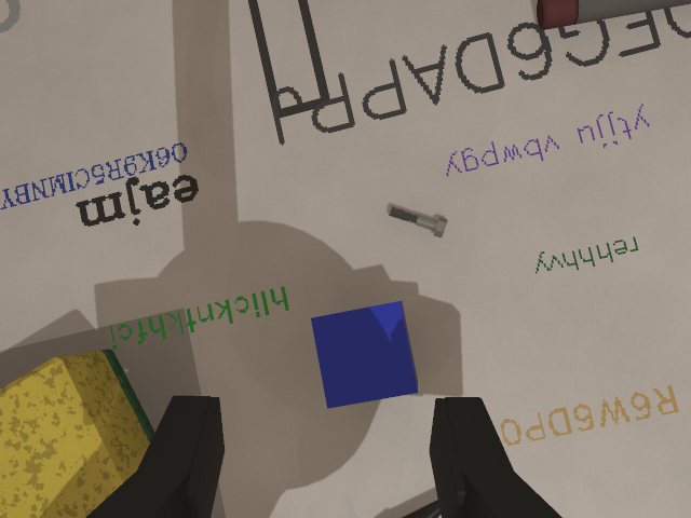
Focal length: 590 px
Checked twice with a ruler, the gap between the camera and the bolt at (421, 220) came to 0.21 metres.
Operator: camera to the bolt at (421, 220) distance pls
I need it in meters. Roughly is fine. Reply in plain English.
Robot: That's given as 0.21 metres.
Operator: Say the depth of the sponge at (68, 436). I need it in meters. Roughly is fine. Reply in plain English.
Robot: That's 0.19 metres.
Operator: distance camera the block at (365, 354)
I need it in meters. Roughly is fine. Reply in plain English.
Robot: 0.19 metres.
